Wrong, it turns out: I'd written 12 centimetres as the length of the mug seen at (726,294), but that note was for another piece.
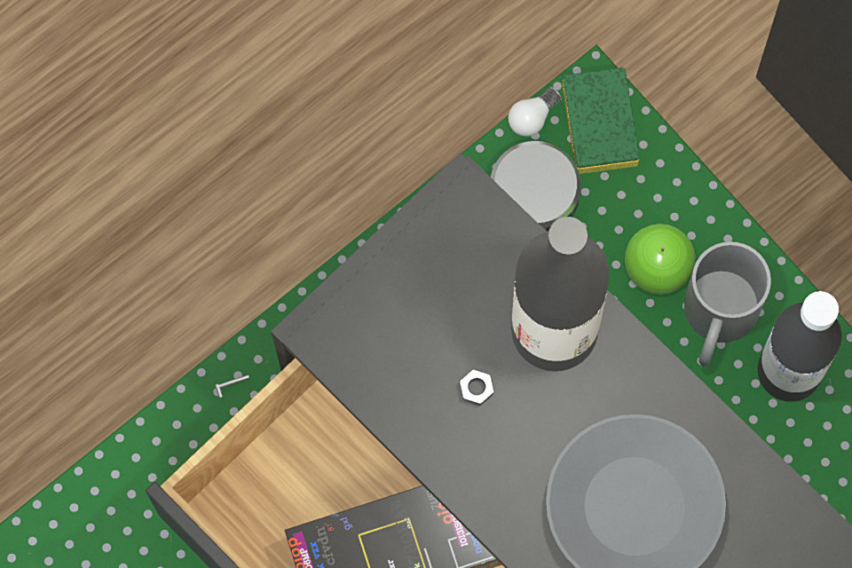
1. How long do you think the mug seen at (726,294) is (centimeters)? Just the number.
10
